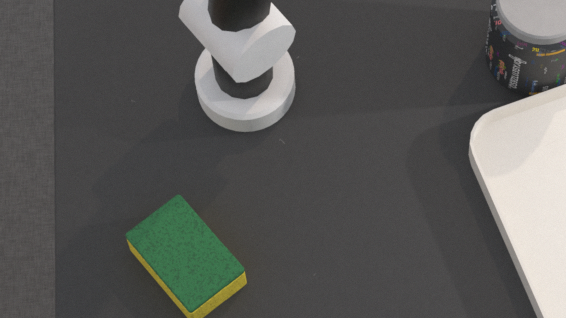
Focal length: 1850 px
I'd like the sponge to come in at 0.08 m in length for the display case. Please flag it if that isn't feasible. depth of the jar about 1.61 m
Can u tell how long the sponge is about 0.1 m
